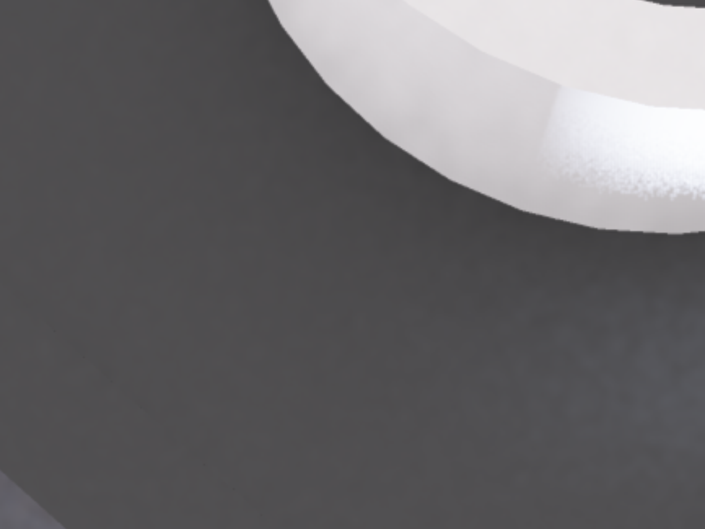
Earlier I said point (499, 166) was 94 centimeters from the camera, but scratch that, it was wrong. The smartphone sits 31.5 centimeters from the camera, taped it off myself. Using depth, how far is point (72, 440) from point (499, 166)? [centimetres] 5.3
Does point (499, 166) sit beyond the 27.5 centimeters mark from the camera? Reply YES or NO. YES
